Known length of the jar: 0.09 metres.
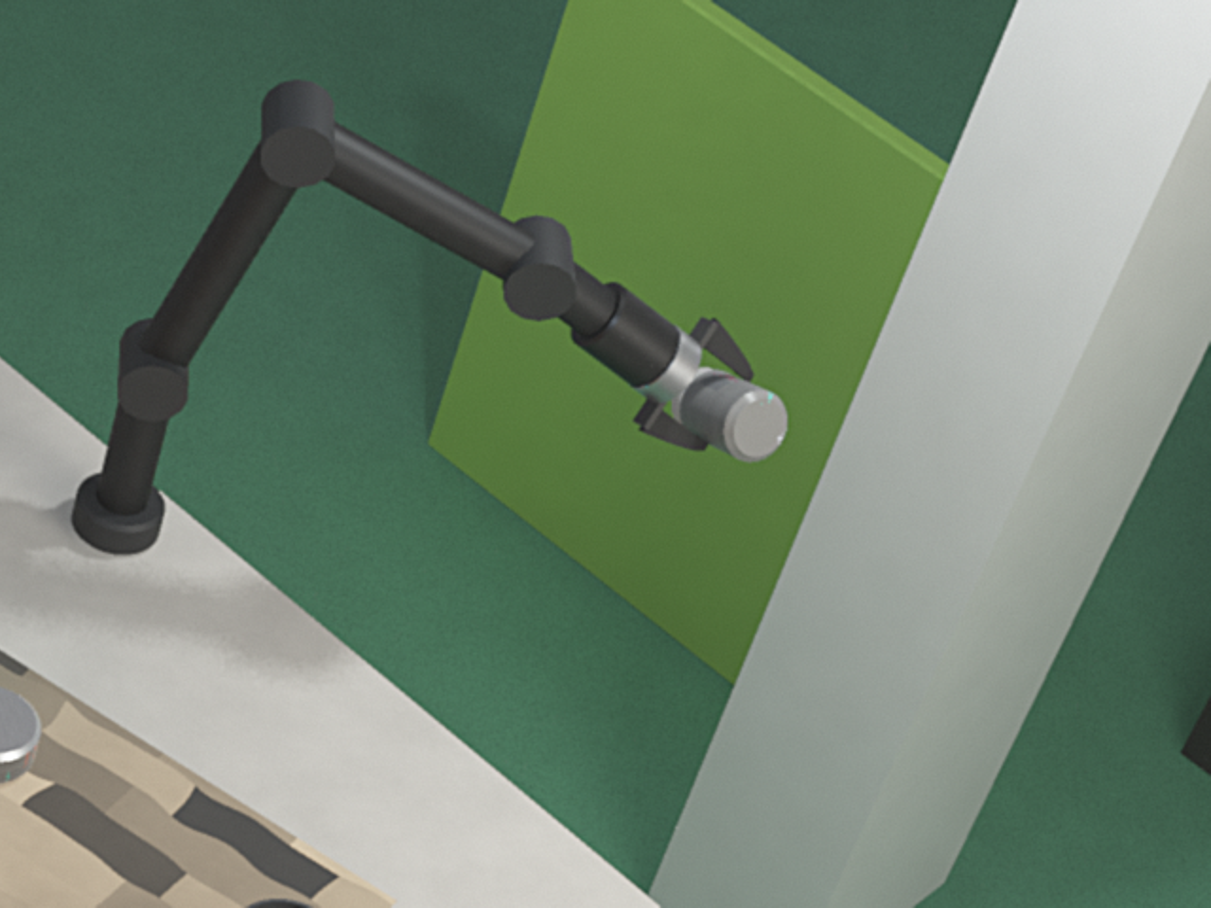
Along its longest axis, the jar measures 0.09 metres.
